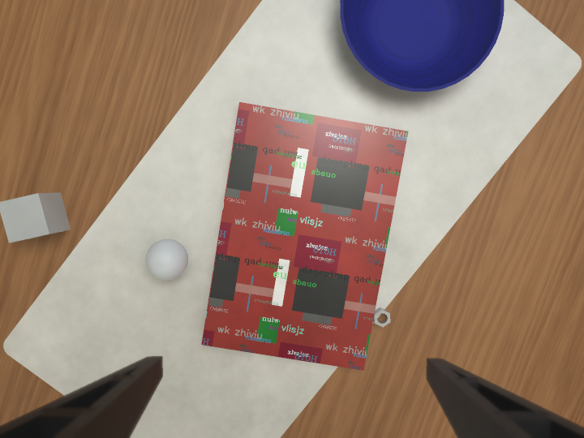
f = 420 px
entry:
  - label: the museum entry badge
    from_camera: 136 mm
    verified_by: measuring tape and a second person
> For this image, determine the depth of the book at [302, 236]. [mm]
414 mm
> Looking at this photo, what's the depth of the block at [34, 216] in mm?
384 mm
